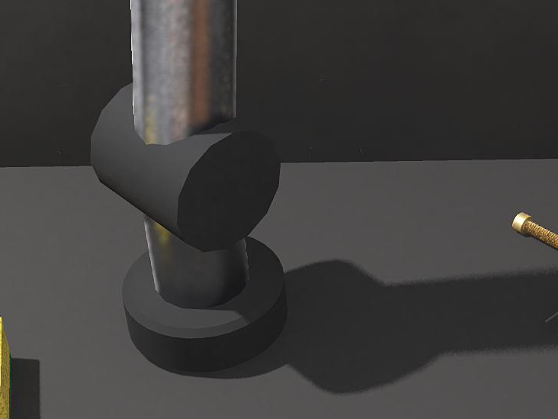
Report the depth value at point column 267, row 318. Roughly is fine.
98 centimetres
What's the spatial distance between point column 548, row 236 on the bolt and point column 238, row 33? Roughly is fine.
24 centimetres
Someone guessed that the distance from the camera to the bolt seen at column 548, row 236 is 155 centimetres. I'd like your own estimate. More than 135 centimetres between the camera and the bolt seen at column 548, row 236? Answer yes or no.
no
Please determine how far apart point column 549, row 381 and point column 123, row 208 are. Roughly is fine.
32 centimetres
